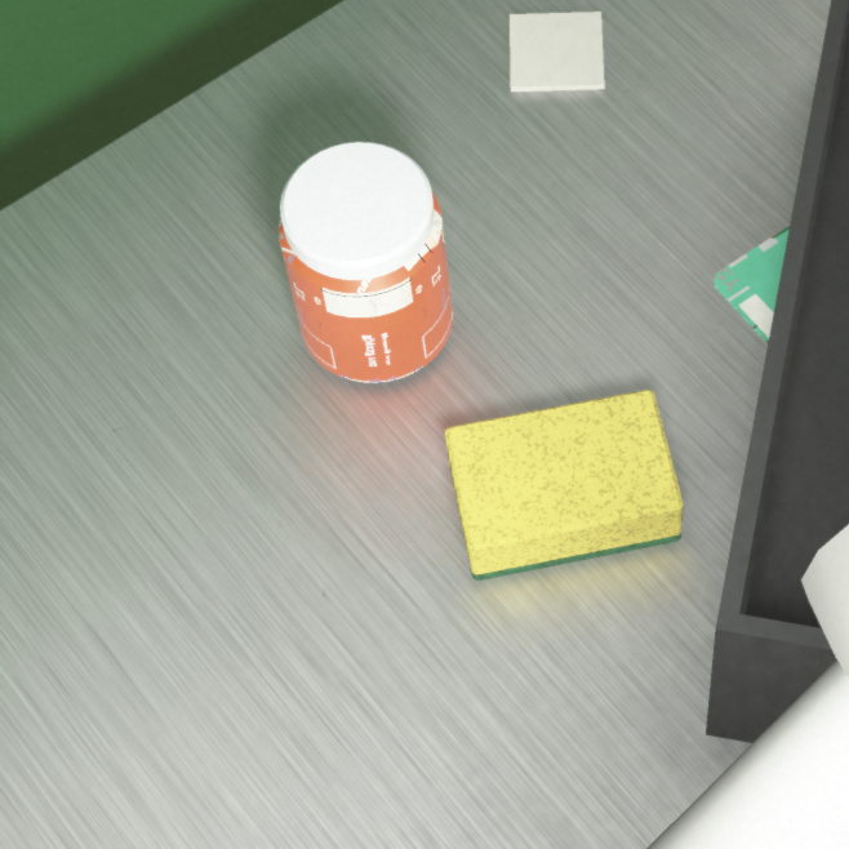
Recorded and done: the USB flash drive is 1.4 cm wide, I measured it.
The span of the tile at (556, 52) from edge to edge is 5 cm.
